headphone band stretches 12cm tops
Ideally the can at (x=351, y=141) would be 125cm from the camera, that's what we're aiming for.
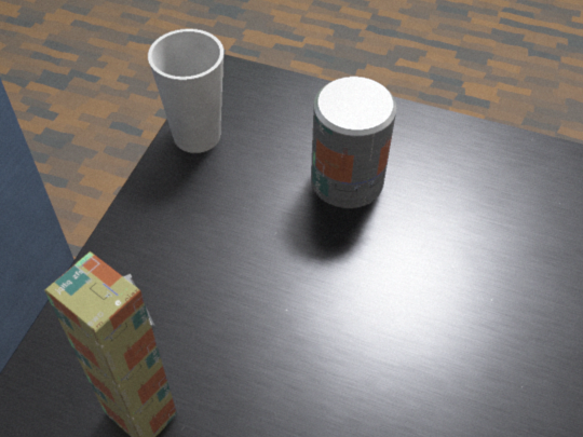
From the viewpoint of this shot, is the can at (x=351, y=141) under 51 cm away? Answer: no
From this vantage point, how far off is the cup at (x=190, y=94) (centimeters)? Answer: approx. 70.2 cm
